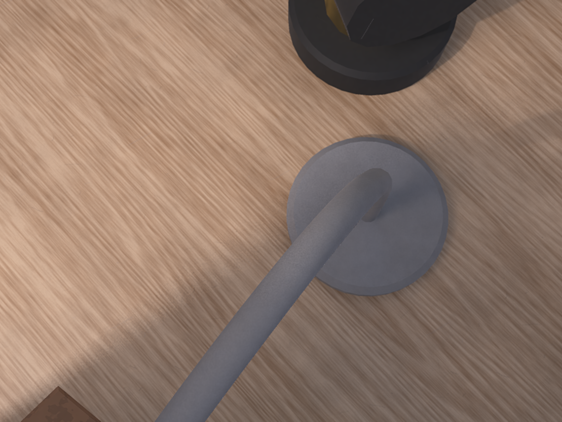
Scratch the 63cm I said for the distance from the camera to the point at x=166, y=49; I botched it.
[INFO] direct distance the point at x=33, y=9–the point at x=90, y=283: 22cm
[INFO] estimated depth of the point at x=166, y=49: 51cm
